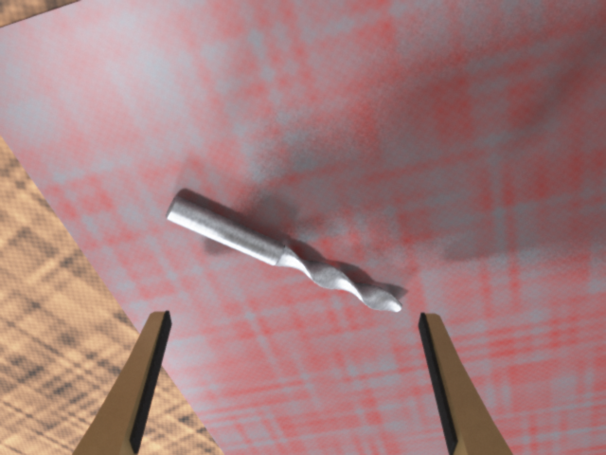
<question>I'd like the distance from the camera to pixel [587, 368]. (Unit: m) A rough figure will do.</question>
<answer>0.16</answer>
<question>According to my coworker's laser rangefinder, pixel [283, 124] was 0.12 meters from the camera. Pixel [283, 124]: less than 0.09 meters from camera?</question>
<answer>Nope.</answer>
